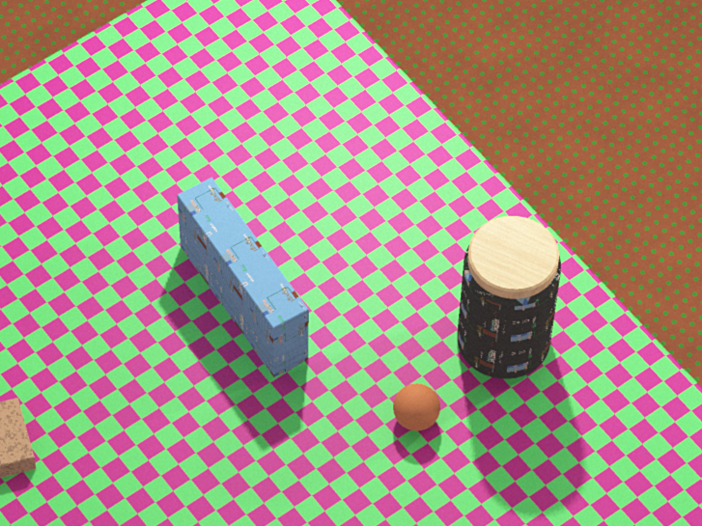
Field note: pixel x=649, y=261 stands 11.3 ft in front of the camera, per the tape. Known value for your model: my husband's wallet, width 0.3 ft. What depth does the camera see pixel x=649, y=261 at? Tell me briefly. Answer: According to the information above, 11.3 ft.
